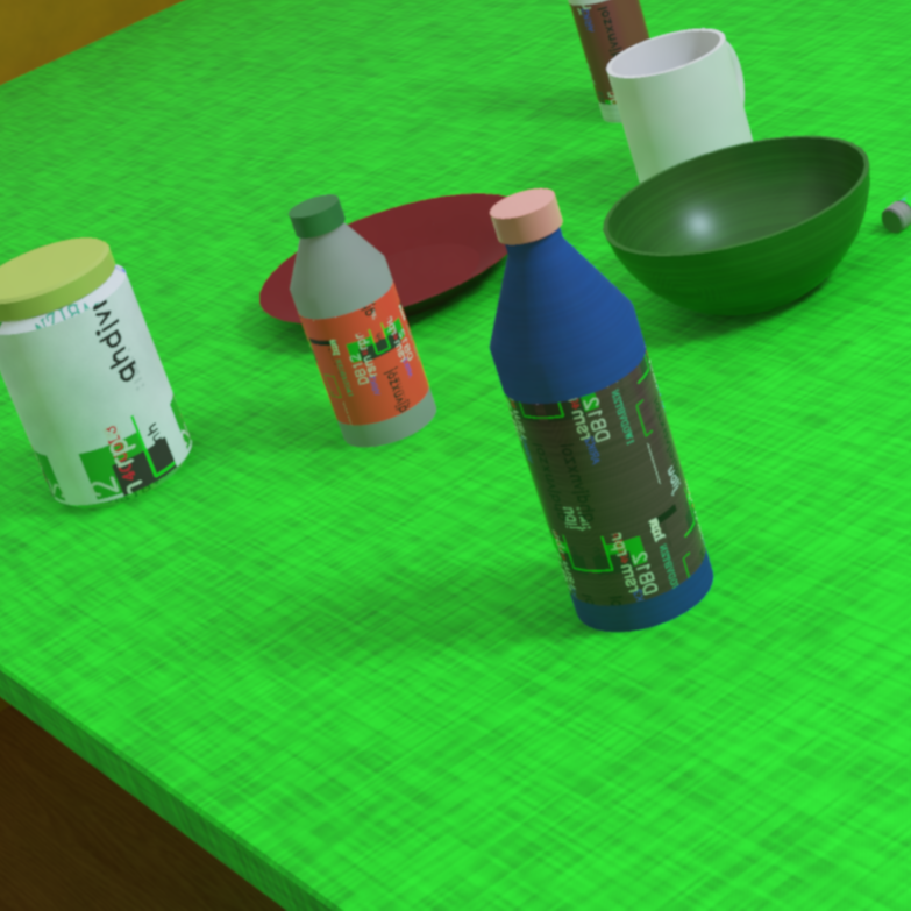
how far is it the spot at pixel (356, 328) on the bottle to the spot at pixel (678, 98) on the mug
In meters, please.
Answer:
0.31
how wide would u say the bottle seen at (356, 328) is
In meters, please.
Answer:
0.06
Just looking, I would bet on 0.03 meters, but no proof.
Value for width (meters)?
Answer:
0.06
